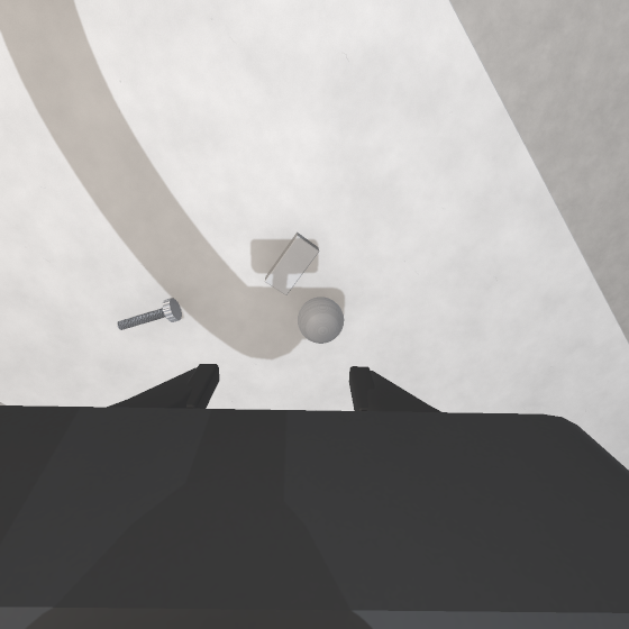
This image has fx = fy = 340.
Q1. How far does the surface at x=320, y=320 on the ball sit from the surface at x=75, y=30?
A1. 35 centimetres

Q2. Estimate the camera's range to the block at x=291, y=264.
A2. 39 centimetres

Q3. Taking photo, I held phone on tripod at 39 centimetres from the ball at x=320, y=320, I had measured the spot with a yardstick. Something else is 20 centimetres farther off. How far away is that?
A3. 59 centimetres

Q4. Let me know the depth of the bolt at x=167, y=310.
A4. 40 centimetres

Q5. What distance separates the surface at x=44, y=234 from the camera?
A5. 38 centimetres

